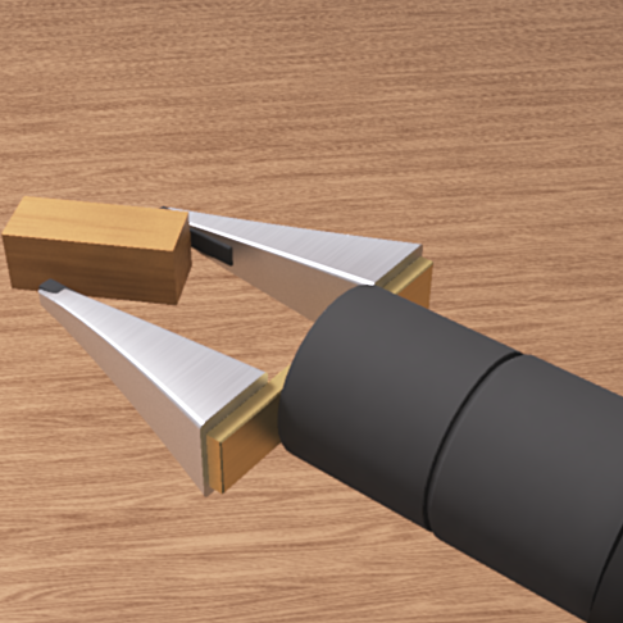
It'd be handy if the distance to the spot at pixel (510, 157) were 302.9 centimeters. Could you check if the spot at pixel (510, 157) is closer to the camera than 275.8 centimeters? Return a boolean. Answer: True
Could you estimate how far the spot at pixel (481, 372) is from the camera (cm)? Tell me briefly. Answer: 33.8 centimeters or so.
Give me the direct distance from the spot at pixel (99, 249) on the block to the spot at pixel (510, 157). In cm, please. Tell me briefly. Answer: Around 204.4 centimeters, point to point.
